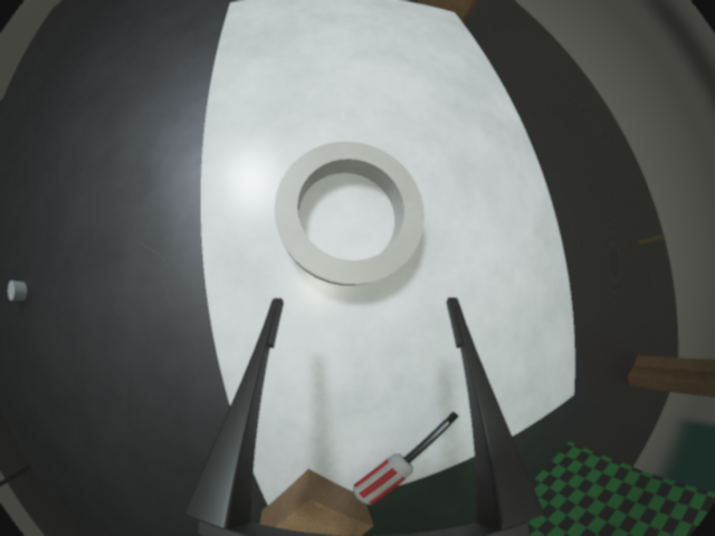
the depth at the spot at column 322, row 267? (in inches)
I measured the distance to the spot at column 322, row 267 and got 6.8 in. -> 6.8
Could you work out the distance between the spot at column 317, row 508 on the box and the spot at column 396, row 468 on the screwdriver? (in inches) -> 2.7
